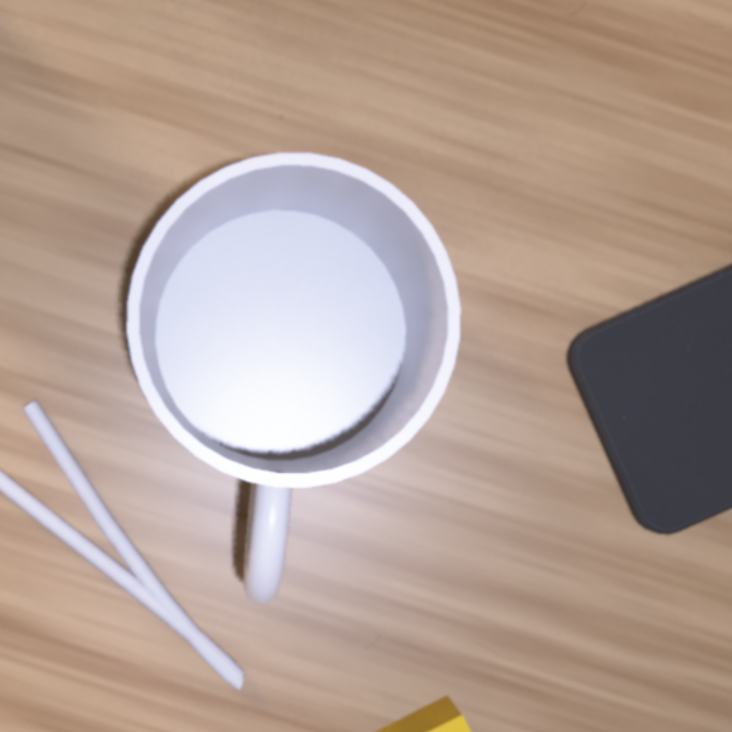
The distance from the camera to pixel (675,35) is 40.7 centimeters.
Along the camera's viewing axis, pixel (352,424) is 38.7 centimeters out.
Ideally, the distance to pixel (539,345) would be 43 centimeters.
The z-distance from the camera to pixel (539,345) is 39.9 centimeters.
